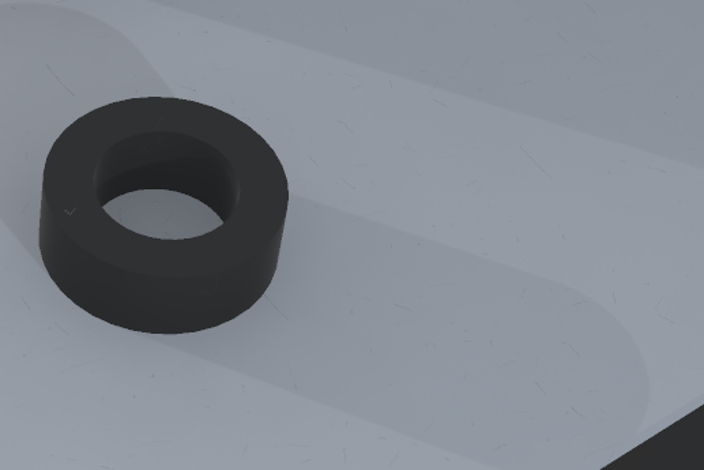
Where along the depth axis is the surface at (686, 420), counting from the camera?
124.3 cm
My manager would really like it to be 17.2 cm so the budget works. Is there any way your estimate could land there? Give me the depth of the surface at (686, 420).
124.3 cm
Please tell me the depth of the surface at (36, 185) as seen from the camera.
57.9 cm
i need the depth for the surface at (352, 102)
61.1 cm
